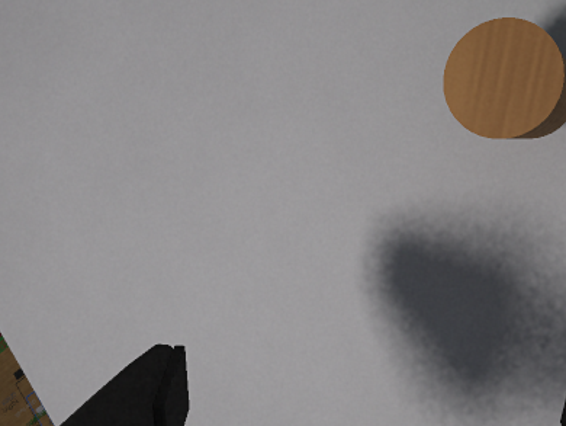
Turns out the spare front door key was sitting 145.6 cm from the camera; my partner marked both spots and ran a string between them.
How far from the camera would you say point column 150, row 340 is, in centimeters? Approximately 28.3 cm.
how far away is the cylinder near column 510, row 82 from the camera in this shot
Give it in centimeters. Somewhere near 15 cm.
